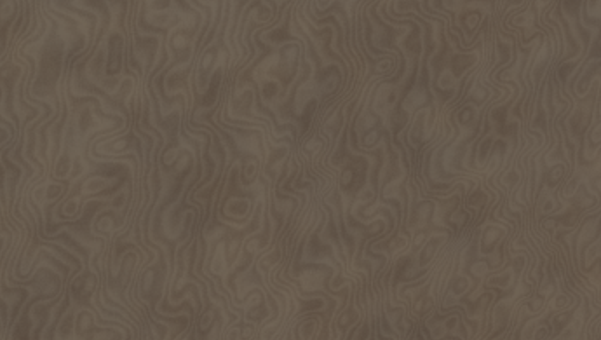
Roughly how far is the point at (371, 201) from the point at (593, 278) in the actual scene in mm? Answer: 134
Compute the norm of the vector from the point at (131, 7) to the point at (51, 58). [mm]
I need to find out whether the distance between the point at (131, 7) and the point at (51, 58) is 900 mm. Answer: 31
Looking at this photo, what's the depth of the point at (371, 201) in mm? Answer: 830
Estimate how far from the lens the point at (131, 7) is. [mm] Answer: 727
